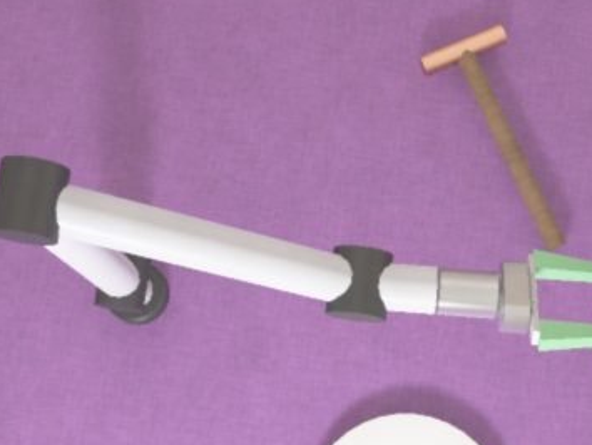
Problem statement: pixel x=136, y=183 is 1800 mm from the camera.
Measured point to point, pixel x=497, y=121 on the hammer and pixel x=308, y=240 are 336 mm apart.
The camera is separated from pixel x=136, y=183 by 1800 mm.
